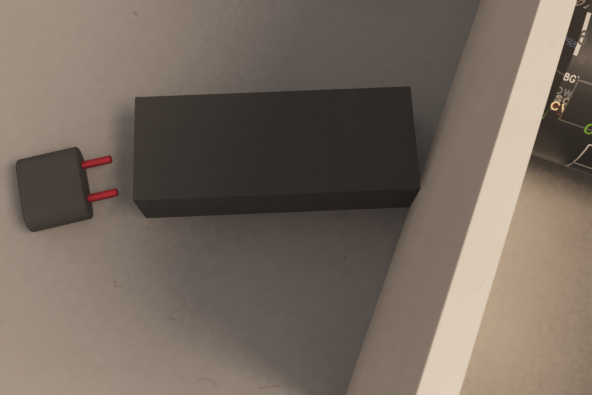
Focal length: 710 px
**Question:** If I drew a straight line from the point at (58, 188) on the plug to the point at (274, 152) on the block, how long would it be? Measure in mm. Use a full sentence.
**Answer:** The 3D distance between the point at (58, 188) on the plug and the point at (274, 152) on the block comes to 113 mm.

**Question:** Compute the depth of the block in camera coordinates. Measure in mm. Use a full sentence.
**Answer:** The z-distance from the camera to the block is 355 mm.

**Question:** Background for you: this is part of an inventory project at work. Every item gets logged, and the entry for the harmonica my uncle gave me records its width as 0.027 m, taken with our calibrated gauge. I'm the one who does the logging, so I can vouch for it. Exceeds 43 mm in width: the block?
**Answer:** yep

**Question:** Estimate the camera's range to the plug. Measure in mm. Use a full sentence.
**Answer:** Along the camera's viewing axis, the plug is 365 mm out.

